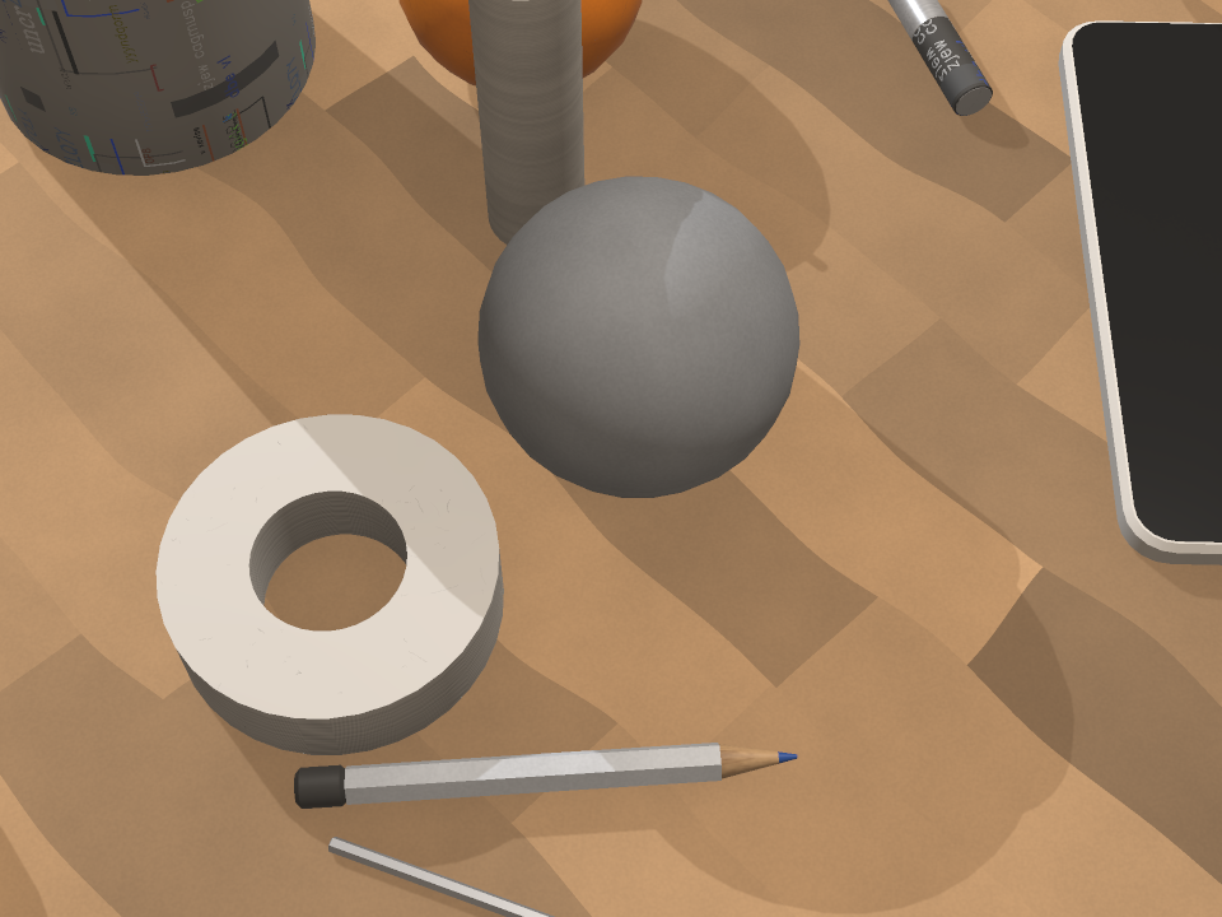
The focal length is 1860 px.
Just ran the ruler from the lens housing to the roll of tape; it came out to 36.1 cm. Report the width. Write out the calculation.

Depth = 36.1 cm (your figure)
Opposite edges: (181, 657), (489, 509)
Size in pixels = sqrt((489 - 181)**2 + (657 - 509)**2) = 342 px
True size = depth * size in pixels / focal length = 36.1 * 342 / 1860 = 6.6 cm
